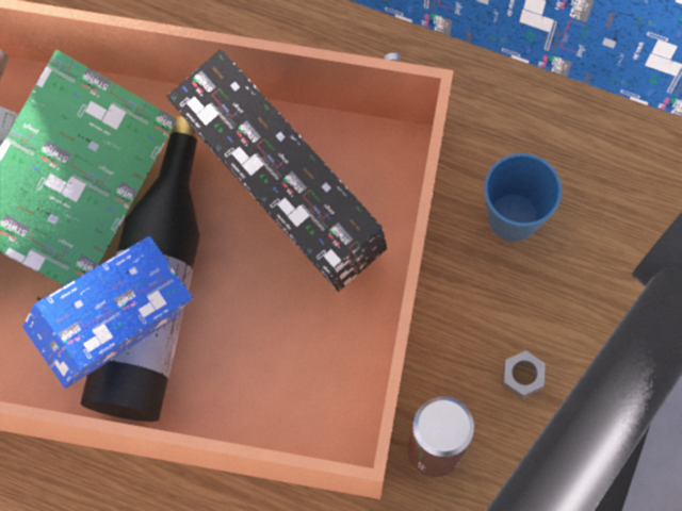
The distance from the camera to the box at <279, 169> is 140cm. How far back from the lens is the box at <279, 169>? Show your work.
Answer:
Distance from the camera ≈ 140.0 cm (your figure)
Answer: 140.0 cm
